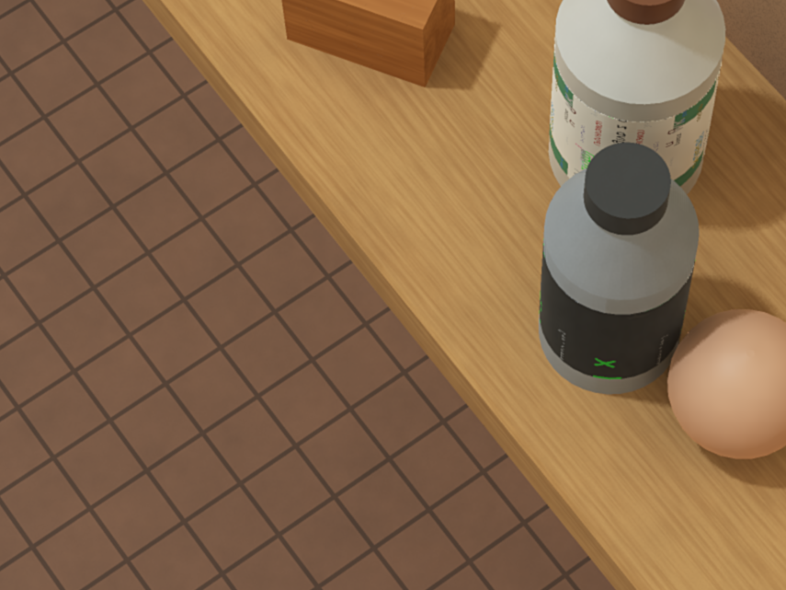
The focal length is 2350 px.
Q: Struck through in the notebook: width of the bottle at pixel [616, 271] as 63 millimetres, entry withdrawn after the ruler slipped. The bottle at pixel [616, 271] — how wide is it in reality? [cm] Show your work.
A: Distance from the camera ≈ 85.2 cm
Opposite edges: (542, 262), (692, 274)
Apparent span = √((692 − 542)² + (274 − 262)²) = 150 px
Real span = distance from the camera × apparent span ÷ focal length = 85.2 × 150 ÷ 2350 = 5.4 cm
